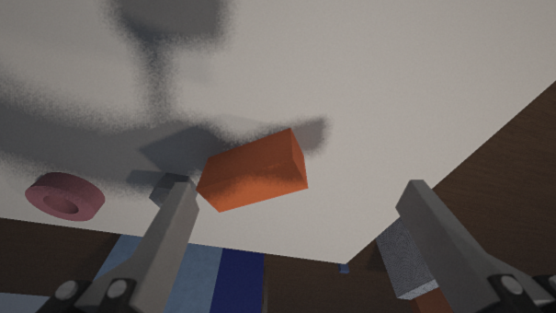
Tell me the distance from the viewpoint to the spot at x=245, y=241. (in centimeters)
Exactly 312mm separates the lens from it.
31.2 cm
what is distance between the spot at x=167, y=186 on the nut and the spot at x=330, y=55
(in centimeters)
approximately 18.6 cm
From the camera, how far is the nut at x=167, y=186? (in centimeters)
approximately 20.6 cm
